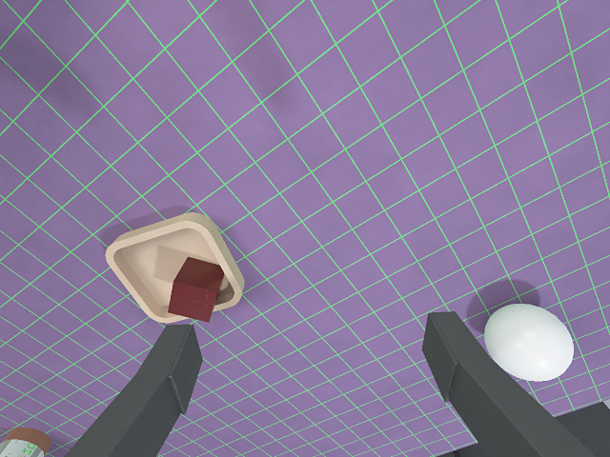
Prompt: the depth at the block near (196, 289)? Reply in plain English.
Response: About 25.7 centimeters.

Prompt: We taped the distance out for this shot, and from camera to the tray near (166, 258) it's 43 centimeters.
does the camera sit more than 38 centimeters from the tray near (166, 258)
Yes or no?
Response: Yes

